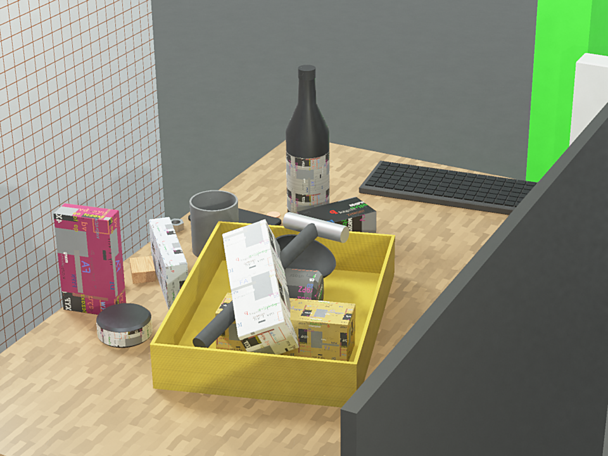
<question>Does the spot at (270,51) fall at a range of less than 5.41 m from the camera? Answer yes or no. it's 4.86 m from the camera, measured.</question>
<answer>Yes</answer>
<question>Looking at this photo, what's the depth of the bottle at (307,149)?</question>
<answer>1.95 m</answer>
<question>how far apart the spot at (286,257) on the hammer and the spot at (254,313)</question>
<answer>0.13 m</answer>
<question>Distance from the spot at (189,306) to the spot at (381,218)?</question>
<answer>0.4 m</answer>
